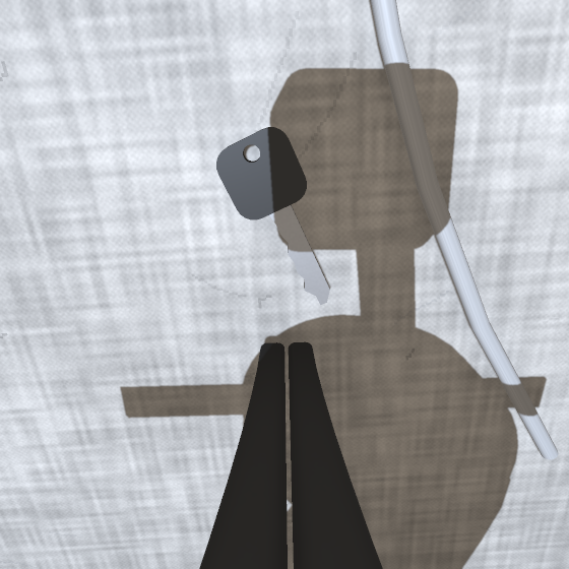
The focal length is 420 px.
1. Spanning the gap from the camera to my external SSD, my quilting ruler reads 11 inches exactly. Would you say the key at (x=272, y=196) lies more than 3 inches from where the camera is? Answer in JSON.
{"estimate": true}
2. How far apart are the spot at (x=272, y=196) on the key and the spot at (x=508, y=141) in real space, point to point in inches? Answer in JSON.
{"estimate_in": 2}
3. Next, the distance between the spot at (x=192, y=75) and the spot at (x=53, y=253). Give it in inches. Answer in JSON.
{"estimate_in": 2}
